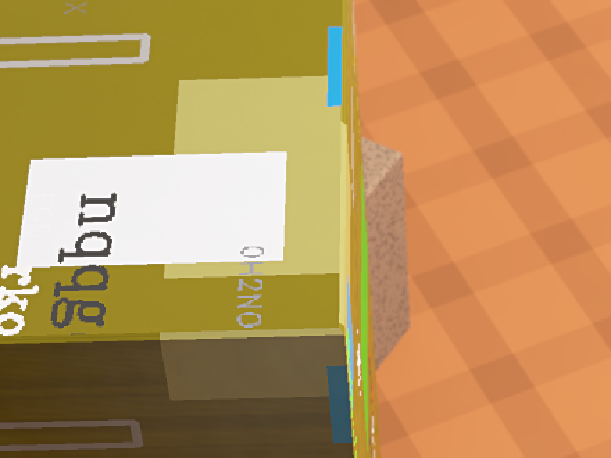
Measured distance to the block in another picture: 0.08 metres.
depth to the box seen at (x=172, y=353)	0.34 metres
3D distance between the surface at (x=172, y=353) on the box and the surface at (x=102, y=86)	0.06 metres
